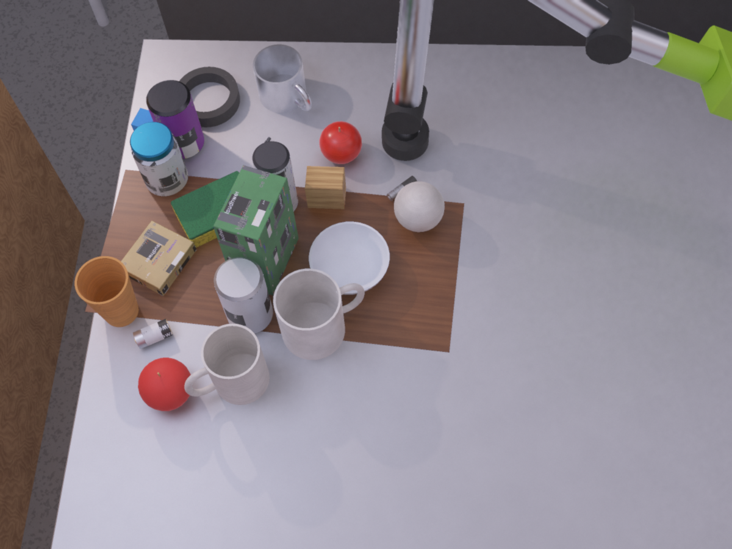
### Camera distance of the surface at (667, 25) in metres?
1.73

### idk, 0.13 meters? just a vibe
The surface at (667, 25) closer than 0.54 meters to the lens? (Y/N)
N

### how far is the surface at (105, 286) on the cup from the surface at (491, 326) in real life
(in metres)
0.55

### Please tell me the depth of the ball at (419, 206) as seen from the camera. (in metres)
1.38

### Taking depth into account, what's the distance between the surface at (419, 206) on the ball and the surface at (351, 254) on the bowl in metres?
0.13

